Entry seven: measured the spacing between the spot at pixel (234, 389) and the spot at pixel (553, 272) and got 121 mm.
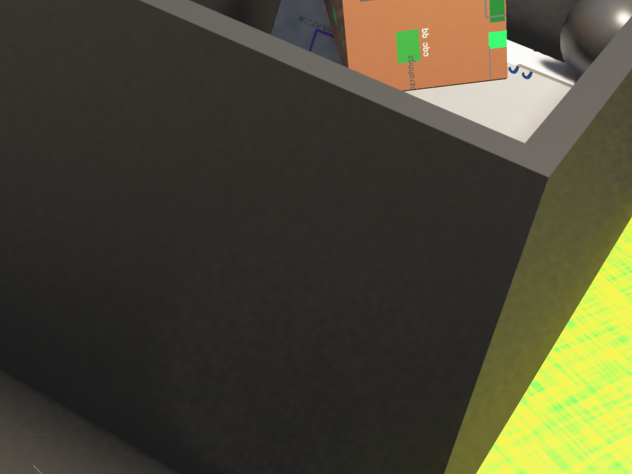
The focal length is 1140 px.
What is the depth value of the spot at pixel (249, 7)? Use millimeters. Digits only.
679
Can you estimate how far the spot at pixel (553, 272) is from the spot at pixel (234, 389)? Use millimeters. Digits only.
121
